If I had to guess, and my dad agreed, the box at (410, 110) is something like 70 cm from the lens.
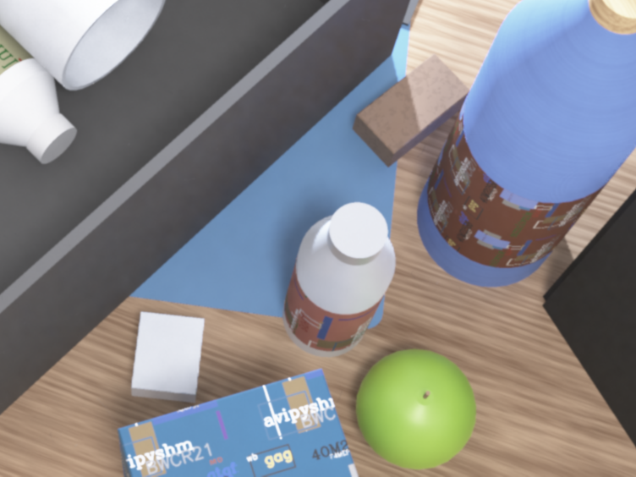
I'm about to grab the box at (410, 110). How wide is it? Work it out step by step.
Distance from the camera ≈ 93.8 cm
Edge pixels: (392, 86), (430, 133)
Span in pixels = √((430 − 392)² + (133 − 86)²) = 60 px
Focal length ≈ 1490 px
Actual span = distance from the camera × span in pixels / focal length = 93.8 × 60 / 1490 = 3.8 cm
